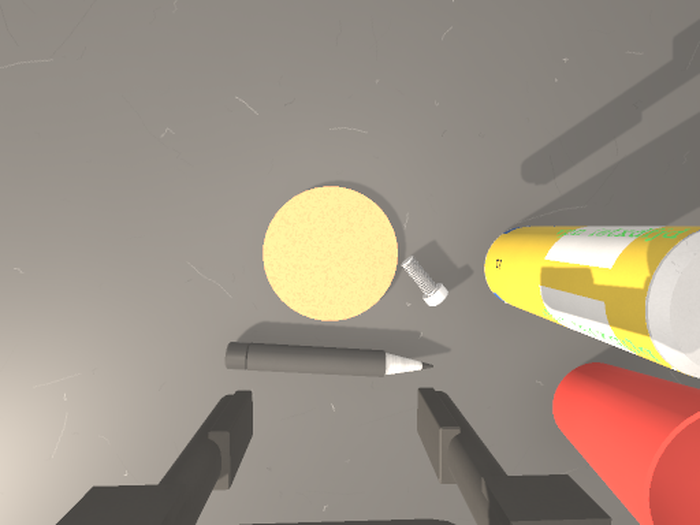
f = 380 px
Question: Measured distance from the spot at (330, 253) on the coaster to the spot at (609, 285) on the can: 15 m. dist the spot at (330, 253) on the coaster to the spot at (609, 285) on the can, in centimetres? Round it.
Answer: About 15 centimetres, going by the photo. Is 15 m a typo?

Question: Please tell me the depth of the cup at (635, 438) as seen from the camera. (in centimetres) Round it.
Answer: 19 centimetres

